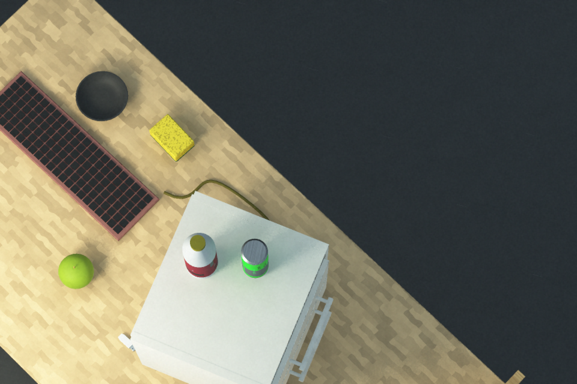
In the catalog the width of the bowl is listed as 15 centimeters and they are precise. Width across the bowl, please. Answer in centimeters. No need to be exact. 15
